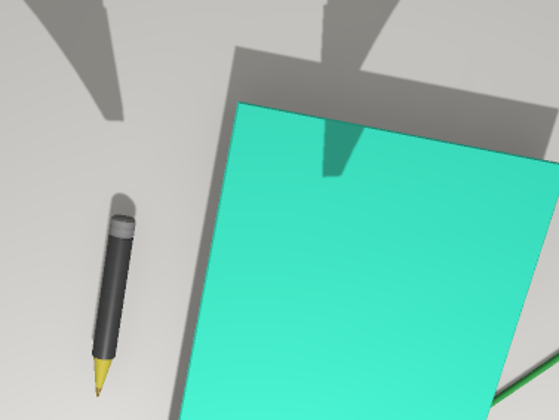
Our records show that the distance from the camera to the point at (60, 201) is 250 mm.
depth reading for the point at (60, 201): 250 mm
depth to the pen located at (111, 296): 247 mm
